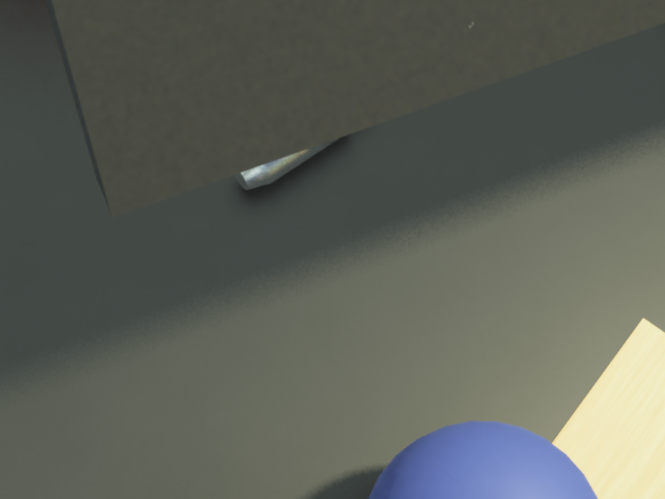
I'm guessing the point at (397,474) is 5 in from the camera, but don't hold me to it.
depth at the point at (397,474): 10 in
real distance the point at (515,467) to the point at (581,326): 3 in
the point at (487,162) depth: 14 in
